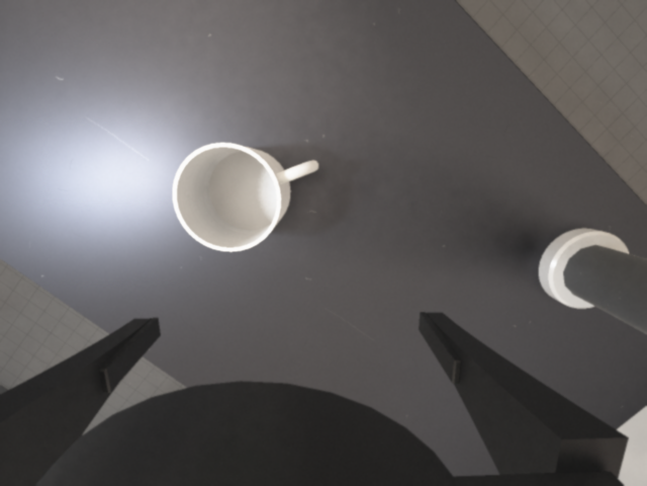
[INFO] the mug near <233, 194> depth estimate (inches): 14
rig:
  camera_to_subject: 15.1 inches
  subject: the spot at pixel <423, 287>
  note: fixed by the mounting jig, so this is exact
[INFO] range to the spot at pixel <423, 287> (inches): 15.1
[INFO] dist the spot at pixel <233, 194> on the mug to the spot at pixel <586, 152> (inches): 15.1
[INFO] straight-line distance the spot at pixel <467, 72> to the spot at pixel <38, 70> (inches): 17
